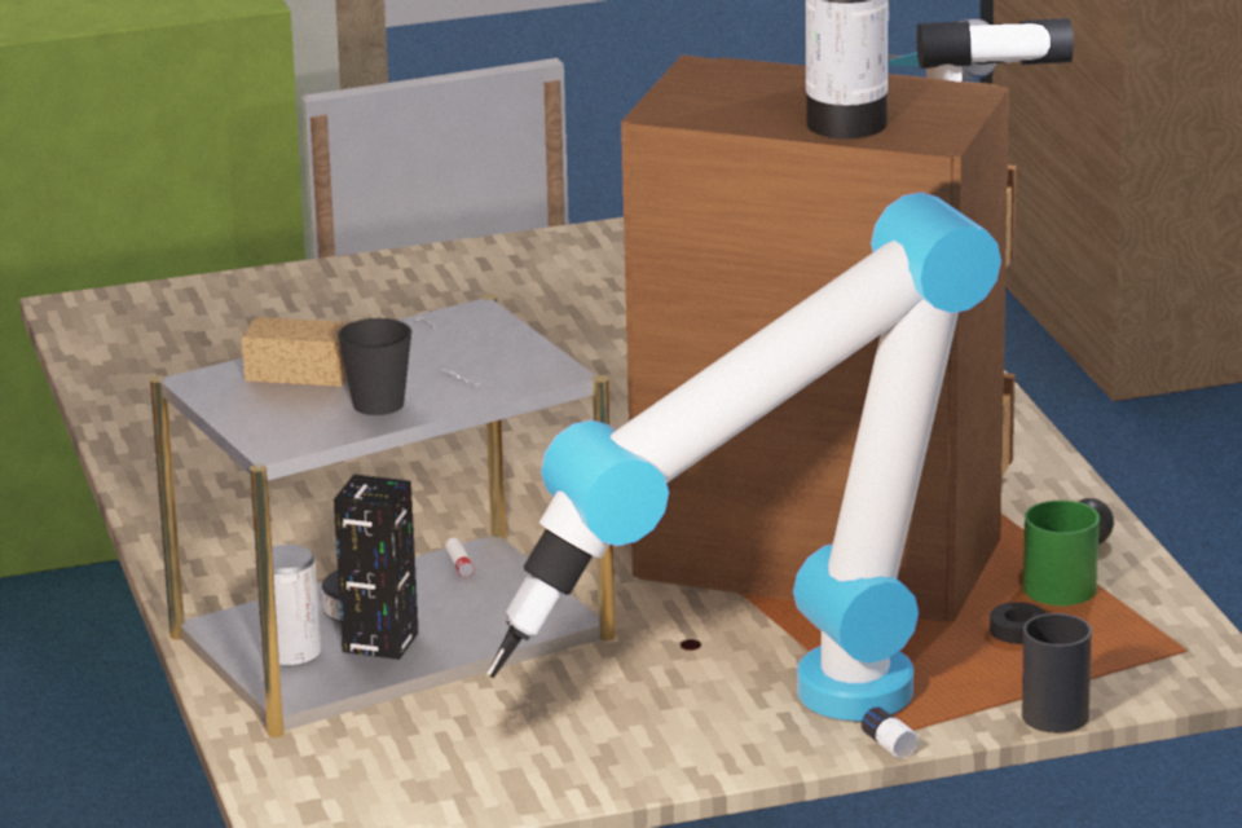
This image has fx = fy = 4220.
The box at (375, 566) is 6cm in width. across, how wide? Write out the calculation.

Actual size: about 6.0 cm (from the question)
So the width is 6.0 cm.
